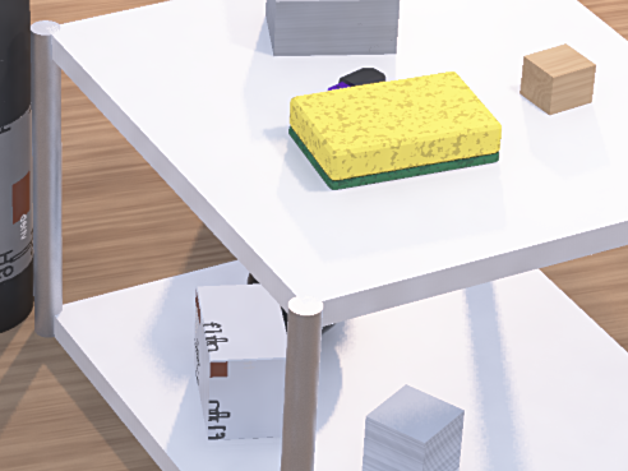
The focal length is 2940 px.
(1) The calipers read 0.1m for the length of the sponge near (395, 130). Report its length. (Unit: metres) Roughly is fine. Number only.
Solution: 0.1
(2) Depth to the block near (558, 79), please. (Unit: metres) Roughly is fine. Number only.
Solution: 1.5
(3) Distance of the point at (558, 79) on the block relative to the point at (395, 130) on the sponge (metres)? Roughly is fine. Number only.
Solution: 0.1
